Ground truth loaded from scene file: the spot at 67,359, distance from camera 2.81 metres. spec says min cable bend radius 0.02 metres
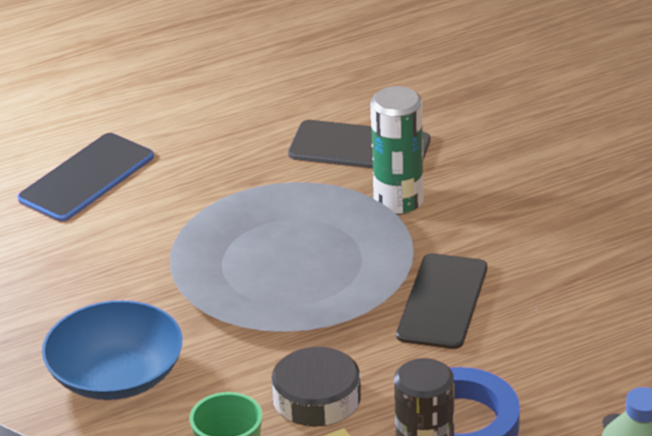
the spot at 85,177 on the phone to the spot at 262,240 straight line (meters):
0.3
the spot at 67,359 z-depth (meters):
2.81
